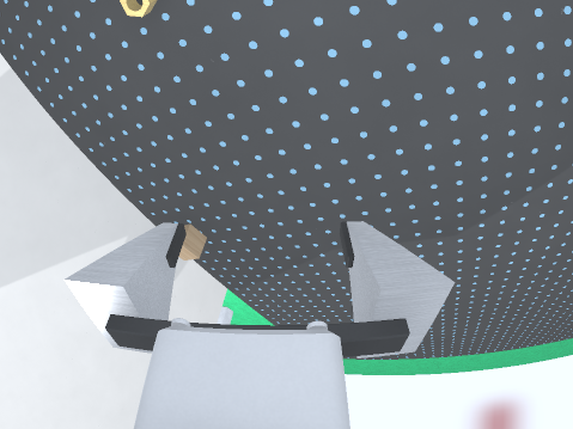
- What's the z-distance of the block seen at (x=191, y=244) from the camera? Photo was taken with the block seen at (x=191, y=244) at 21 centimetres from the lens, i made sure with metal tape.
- 21 centimetres
